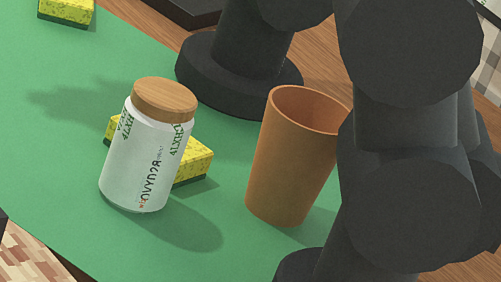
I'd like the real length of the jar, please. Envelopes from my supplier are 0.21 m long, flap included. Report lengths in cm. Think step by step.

Depth: about 138.6 cm
Endpoints: (127, 210), (170, 79)
Size in the image = sqrt((170 - 127)^2 + (210 - 79)^2) = 138 px
Focal length: about 1580 px
Actual size = depth * size in the image / focal length = 138.6 * 138 / 1580 = 12.1 cm
